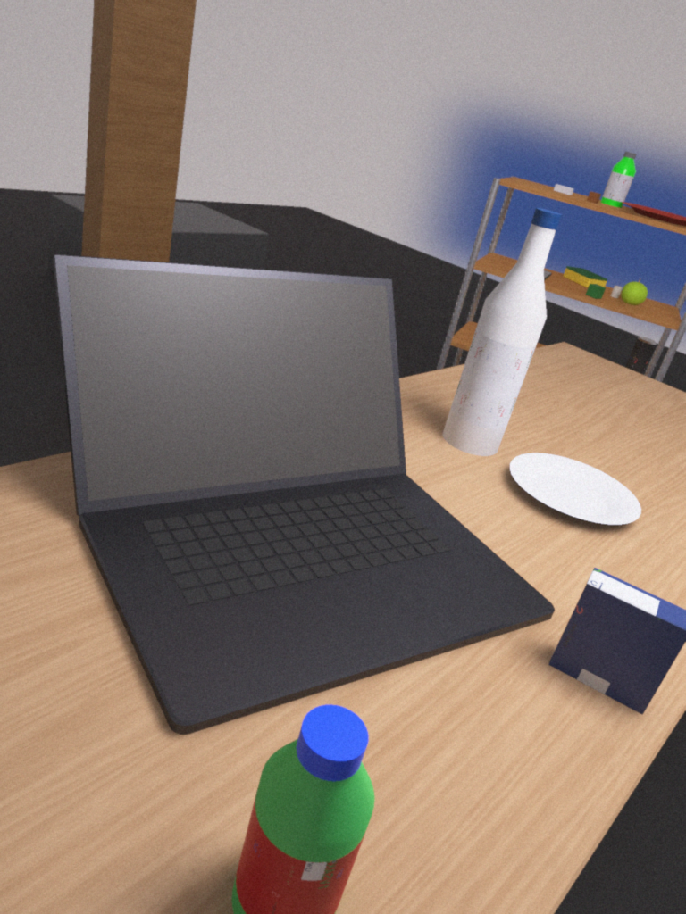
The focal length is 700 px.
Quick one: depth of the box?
535mm

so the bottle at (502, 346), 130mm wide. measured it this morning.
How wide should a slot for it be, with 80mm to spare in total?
210mm

